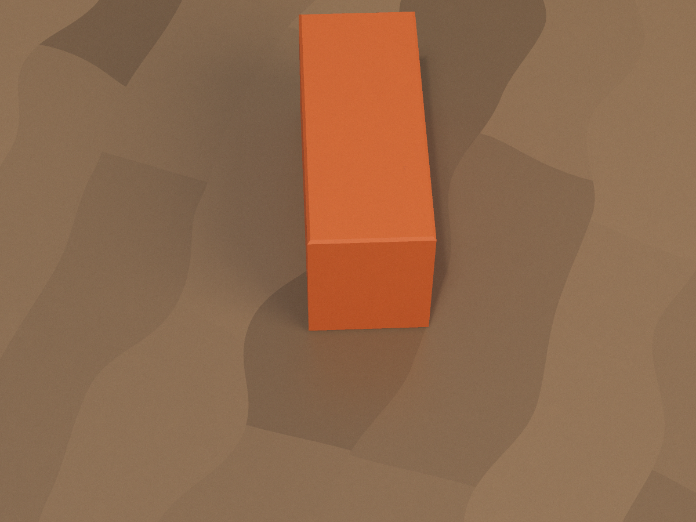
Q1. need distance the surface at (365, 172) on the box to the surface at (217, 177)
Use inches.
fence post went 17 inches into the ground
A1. 2.7 inches

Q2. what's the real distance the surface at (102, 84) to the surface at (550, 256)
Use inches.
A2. 5.9 inches

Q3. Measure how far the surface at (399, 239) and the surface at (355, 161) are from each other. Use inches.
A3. 1.1 inches

